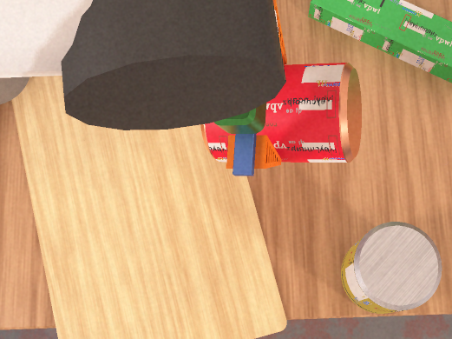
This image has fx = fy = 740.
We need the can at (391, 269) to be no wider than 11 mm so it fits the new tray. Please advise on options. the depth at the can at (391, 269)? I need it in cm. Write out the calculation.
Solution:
True span ≈ 7.2 cm
Edge pixels: (361, 239), (423, 301)
Span in the image = √((423 - 361)² + (301 - 239)²) = 88 px
Depth = focal length × true span / span in the image = 740 × 7.2 / 88 = 60.5 cm
